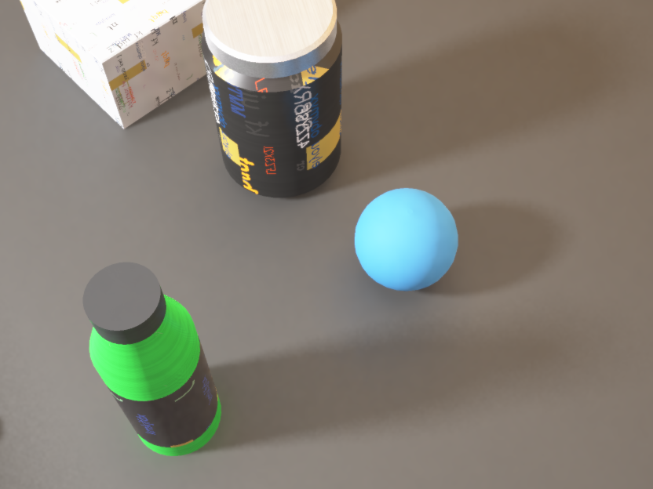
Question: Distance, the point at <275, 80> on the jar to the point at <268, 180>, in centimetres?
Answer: 8.2

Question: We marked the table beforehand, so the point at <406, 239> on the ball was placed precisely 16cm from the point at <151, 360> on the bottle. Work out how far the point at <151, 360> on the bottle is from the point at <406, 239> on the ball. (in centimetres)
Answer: 16

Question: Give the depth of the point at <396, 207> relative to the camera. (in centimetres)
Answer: 45.6

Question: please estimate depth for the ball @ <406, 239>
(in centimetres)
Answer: 44.9

